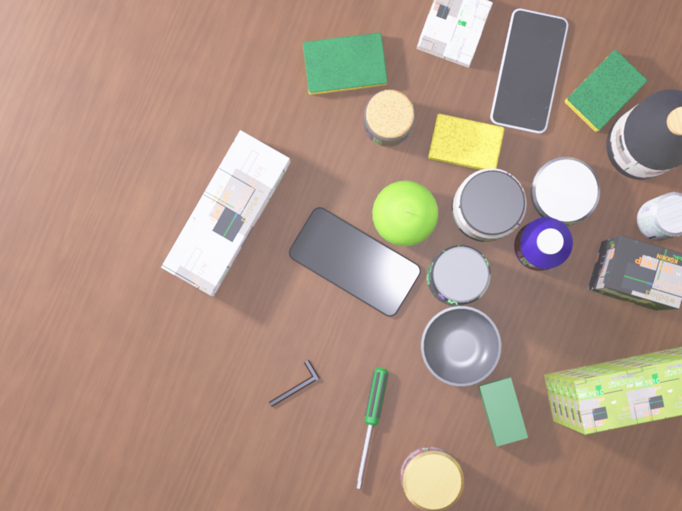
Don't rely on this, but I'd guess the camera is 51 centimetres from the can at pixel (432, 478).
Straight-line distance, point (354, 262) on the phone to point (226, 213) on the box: 18 centimetres.
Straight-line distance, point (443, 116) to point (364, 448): 43 centimetres.
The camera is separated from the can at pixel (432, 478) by 246 centimetres.
